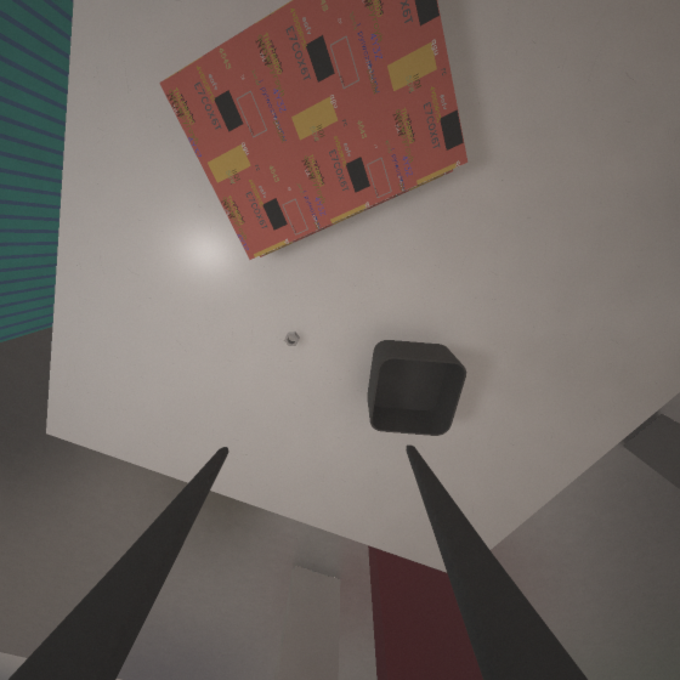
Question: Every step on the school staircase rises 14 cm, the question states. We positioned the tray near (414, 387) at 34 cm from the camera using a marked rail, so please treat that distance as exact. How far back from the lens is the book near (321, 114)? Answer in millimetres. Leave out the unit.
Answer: 210

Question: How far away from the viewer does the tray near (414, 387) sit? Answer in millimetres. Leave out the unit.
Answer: 340

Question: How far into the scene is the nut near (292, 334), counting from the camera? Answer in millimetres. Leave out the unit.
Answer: 310

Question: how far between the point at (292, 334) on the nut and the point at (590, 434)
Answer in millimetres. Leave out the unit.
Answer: 441

